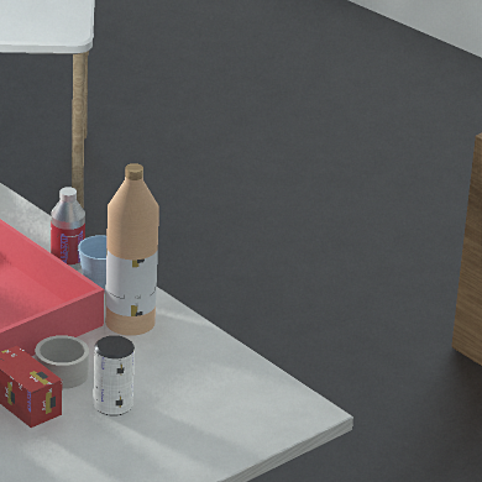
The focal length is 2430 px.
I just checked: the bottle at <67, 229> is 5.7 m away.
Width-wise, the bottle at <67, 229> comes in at 0.08 m.
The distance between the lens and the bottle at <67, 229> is 5.7 m.
